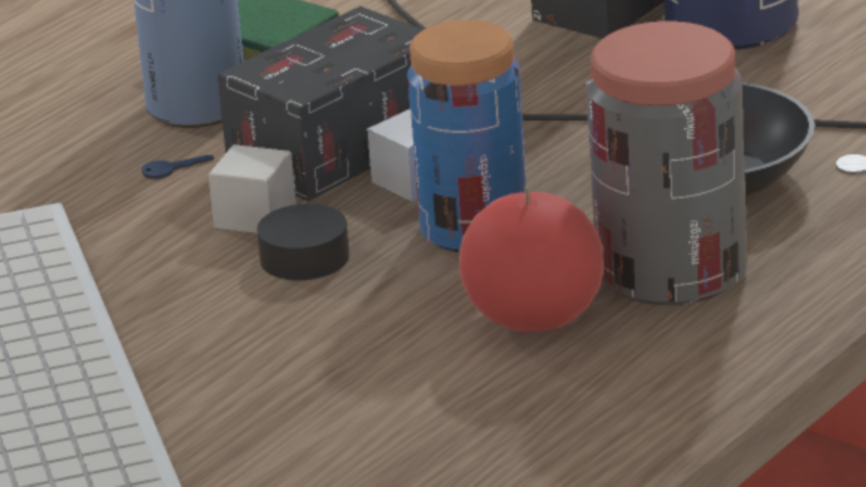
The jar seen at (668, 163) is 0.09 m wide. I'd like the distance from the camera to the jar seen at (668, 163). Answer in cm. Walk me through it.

Actual size = 9.0 cm (your figure)
Edge pixels: (590, 166), (742, 161)
Size in the image = √((742 - 590)² + (166 - 161)²) = 152 px
Focal length ≈ 3480 px
Depth = focal length × actual size / size in the image = 3480 × 9.0 / 152 = 206.1 cm
